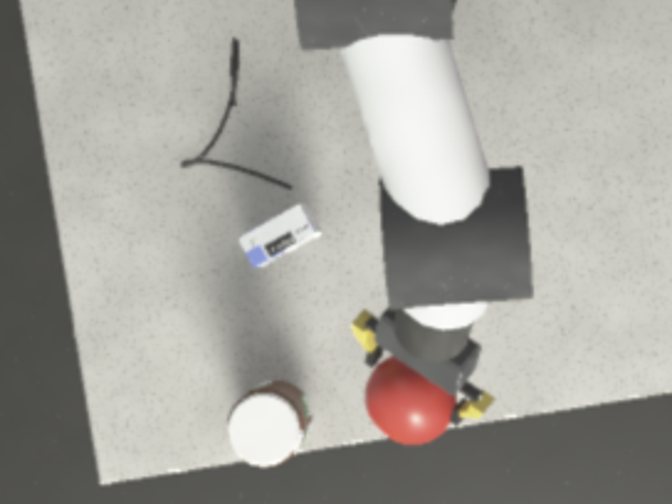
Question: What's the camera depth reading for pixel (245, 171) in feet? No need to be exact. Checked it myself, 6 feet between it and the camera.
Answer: 6 feet

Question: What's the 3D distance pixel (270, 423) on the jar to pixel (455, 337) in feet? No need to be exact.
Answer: 1 foot

